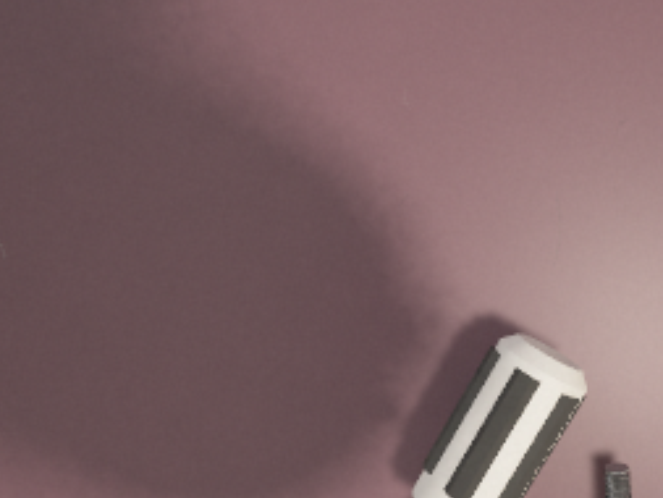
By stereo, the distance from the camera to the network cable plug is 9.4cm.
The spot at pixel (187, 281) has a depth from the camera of 17cm.
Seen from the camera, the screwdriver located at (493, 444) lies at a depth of 14cm.
